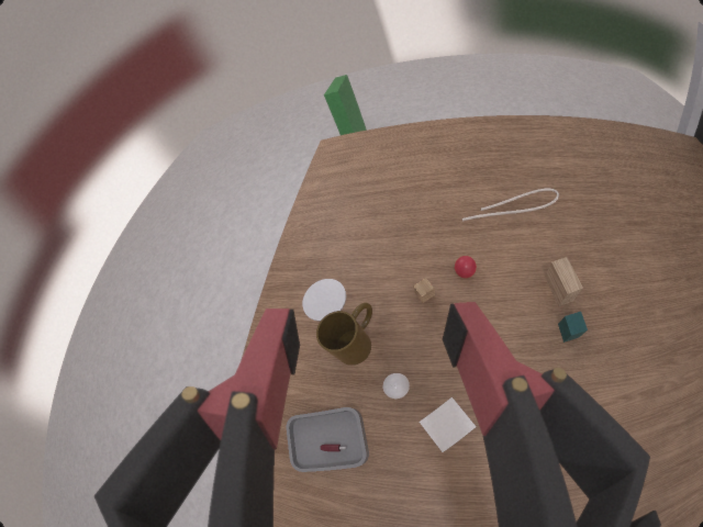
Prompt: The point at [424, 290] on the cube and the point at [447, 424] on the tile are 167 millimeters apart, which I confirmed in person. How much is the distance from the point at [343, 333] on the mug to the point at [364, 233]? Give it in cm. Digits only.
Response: 17.6

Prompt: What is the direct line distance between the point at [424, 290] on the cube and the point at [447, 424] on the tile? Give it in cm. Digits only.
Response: 16.7

